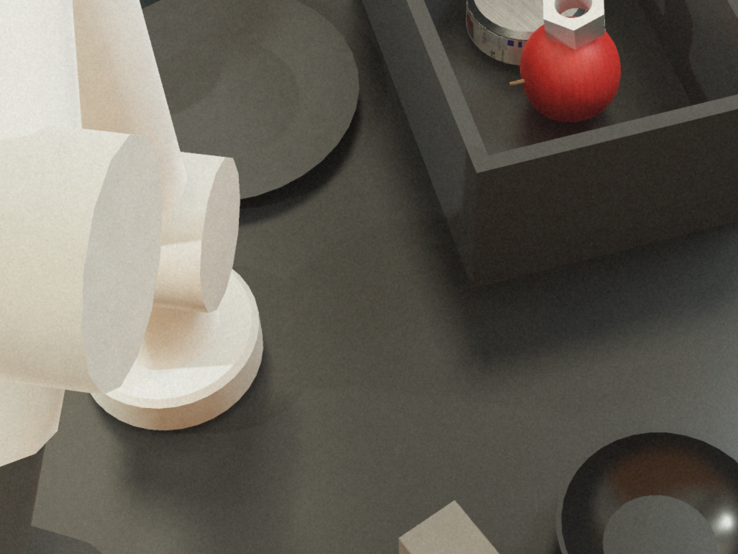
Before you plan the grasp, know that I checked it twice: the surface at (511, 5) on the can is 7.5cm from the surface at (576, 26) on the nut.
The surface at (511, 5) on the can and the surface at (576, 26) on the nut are 7.5cm apart.
